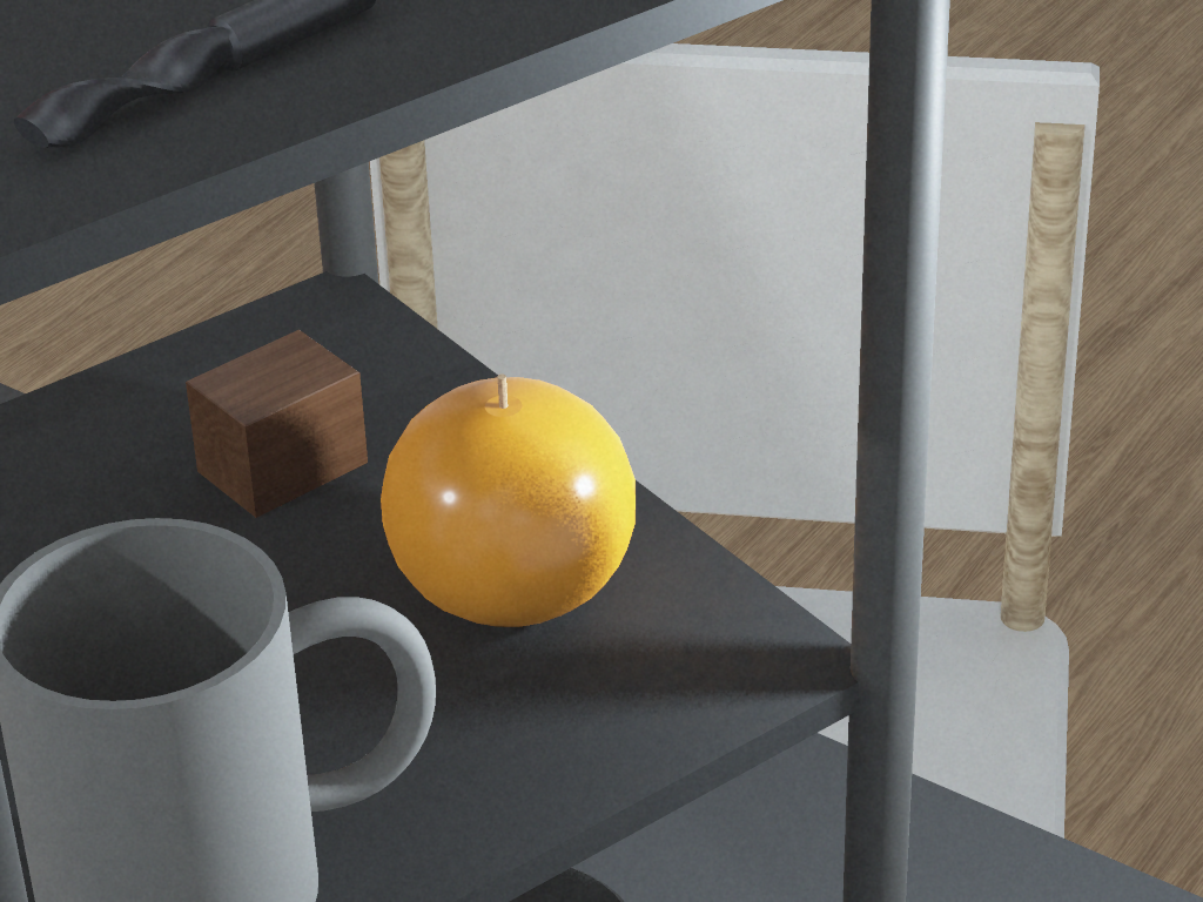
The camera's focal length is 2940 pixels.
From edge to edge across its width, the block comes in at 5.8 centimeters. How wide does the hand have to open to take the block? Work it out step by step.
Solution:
Real size ≈ 5.8 cm (given)
There's nothing to calculate: the width is 5.8 cm.
